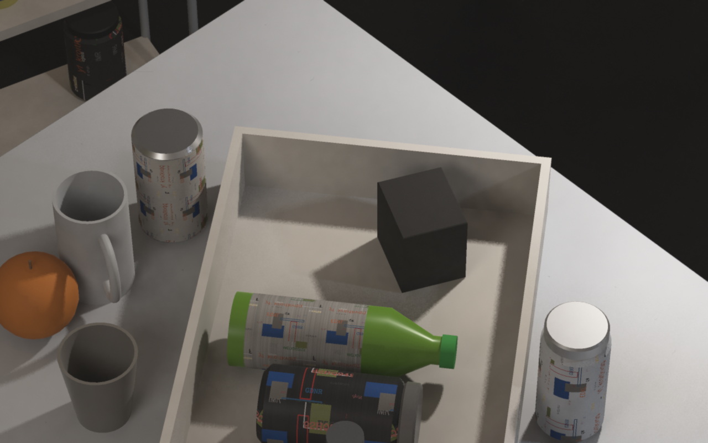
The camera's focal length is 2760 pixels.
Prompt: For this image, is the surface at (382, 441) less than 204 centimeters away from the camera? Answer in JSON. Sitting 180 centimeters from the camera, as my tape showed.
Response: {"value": true}

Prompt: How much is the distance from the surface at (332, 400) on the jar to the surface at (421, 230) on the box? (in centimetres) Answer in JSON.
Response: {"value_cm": 16}

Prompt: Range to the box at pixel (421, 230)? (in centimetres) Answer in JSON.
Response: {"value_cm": 189}

